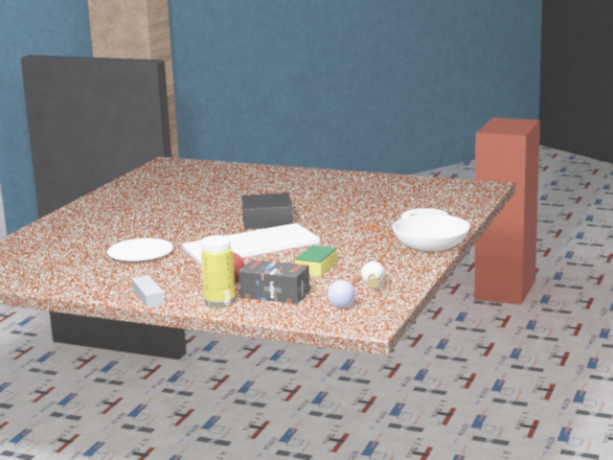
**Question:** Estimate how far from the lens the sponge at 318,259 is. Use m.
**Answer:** 2.61 metres

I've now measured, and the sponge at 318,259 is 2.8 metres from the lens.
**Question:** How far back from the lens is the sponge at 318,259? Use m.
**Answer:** 2.8 metres

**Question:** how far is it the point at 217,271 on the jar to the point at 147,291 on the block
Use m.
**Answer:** 0.18 metres

